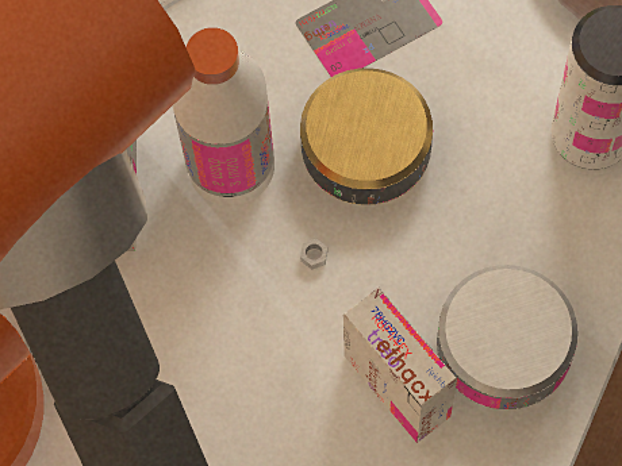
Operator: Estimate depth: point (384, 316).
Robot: 105.5 centimetres
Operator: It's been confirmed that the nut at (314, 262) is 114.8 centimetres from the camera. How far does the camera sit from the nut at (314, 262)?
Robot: 114.8 centimetres
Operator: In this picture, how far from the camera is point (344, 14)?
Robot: 122 centimetres
